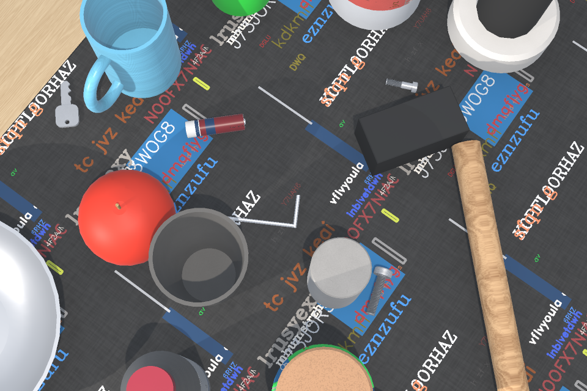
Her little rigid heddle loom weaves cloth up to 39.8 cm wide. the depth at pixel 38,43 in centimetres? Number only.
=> 165
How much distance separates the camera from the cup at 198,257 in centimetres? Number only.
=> 71.5
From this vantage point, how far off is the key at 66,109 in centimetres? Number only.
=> 74.4
